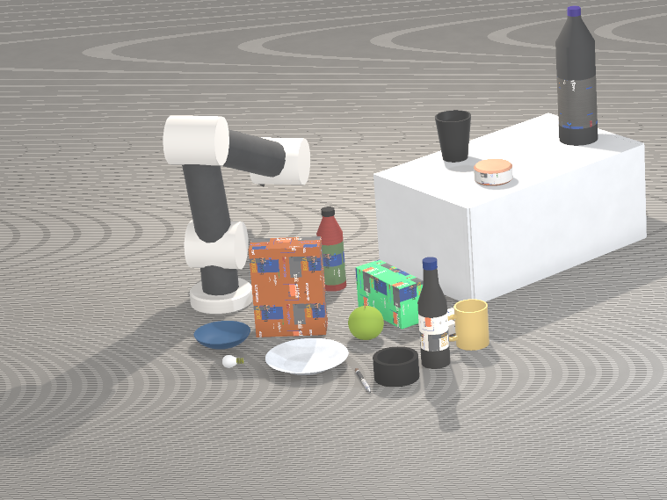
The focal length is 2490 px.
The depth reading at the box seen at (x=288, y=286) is 5.28 m.
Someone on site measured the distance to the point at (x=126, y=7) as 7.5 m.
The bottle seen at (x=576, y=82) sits 5.42 m from the camera.
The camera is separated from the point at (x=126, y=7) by 7.5 m.
